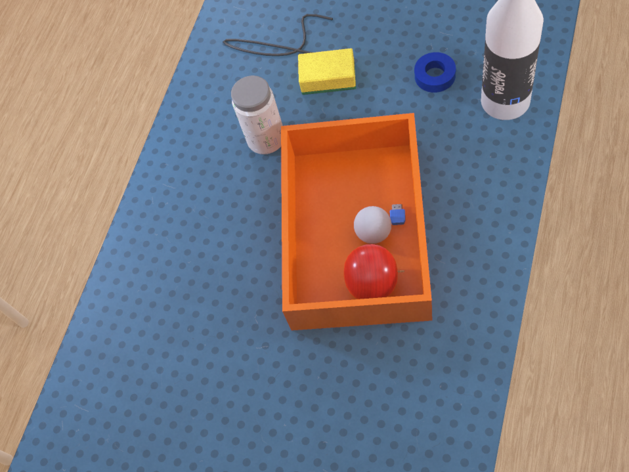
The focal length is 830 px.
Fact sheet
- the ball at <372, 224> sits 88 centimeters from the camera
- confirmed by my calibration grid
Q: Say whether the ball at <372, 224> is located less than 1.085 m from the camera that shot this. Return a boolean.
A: true
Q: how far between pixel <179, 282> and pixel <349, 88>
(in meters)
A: about 0.313 m
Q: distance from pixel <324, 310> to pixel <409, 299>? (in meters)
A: about 0.086 m
